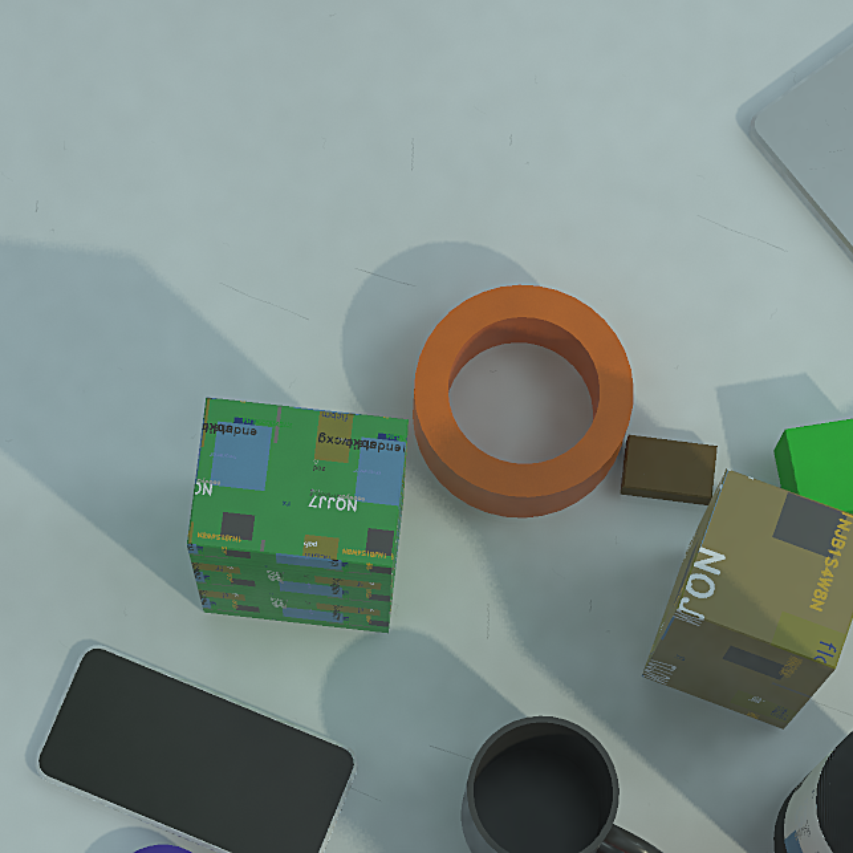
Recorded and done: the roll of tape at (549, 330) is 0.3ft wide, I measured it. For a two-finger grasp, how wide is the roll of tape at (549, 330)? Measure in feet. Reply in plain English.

0.3ft wide.

